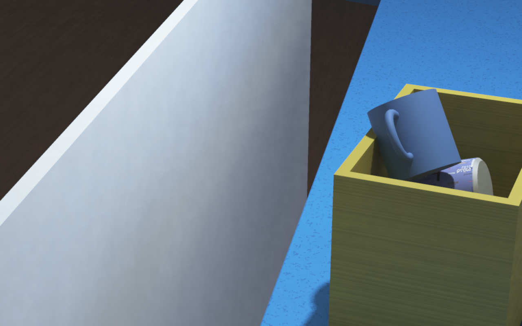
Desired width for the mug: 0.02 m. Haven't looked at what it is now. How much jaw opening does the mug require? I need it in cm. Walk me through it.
Depth ≈ 132.6 cm
Endpoints: (379, 148), (448, 124)
Size in the image = √((448 - 379)² + (148 - 124)²) = 73 px
Focal length ≈ 1140 px
Physical size = depth · size in the image / focal length = 132.6 · 73 / 1140 = 8.5 cm
